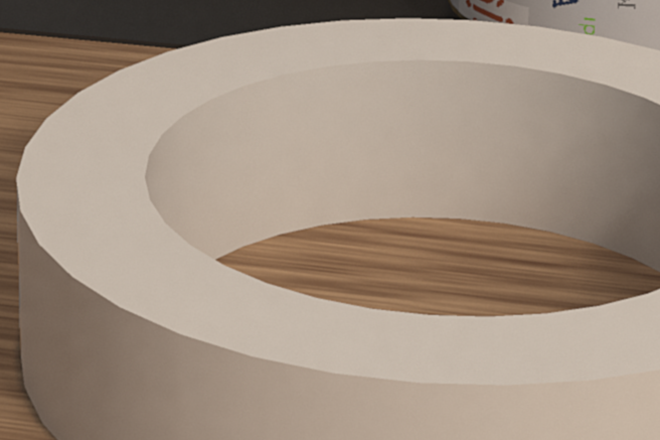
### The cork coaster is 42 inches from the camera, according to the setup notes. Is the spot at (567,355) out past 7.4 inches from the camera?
Yes

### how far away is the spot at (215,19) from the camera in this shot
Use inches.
About 17.5 inches

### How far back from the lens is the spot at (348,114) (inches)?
About 14.6 inches

